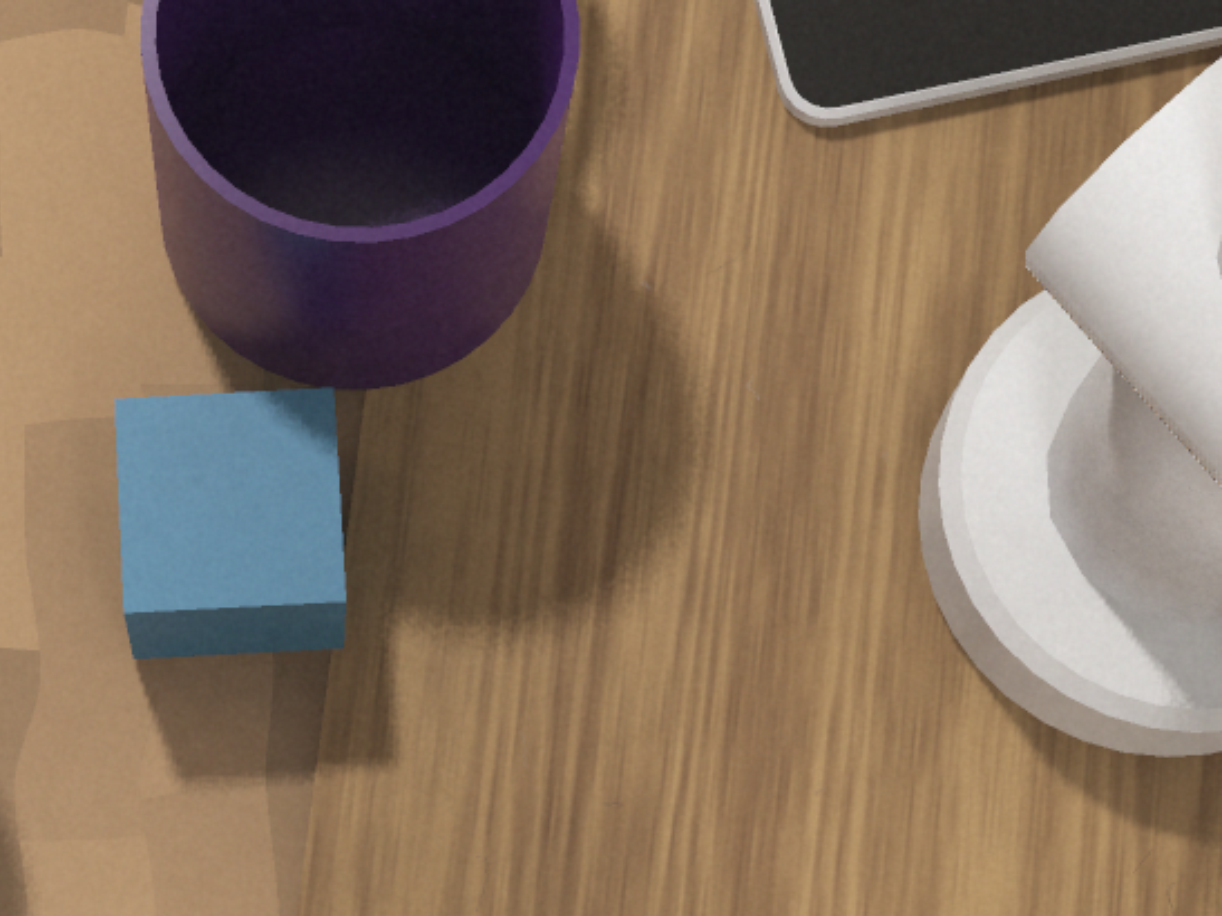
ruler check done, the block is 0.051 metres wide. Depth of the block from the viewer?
~0.894 metres
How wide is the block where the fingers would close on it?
0.051 metres
